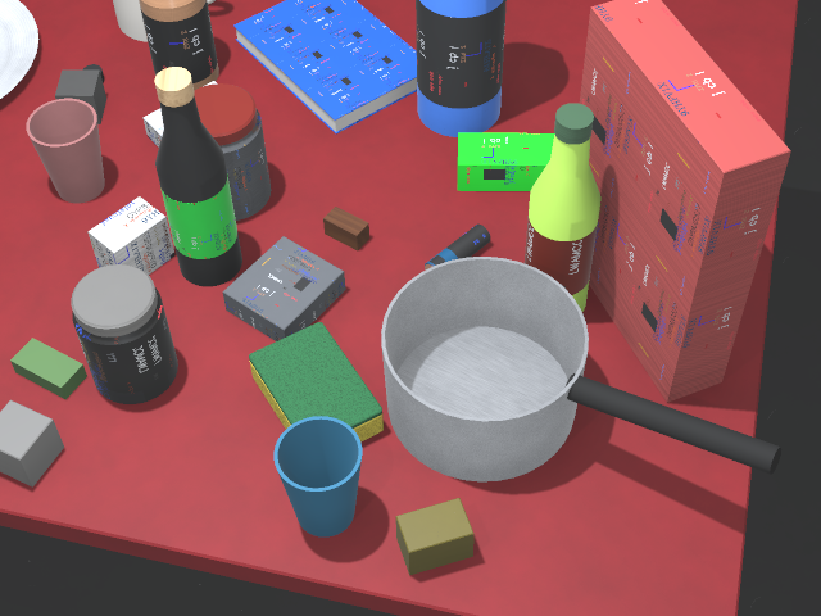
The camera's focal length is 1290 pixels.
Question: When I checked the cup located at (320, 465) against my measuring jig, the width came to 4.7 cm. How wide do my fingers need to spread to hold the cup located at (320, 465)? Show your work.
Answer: Real span = 4.7 cm (from the question)
Answer: 4.7 cm
